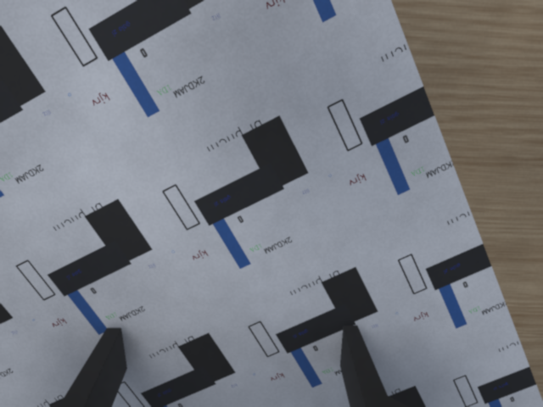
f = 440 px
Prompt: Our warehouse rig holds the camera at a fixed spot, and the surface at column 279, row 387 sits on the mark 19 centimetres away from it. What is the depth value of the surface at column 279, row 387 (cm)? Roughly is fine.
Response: 19 centimetres.

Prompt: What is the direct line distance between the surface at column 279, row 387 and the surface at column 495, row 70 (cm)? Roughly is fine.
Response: 15 centimetres.

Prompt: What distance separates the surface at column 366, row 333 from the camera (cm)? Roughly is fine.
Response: 18 centimetres.

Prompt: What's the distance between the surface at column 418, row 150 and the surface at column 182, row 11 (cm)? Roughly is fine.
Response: 9 centimetres.

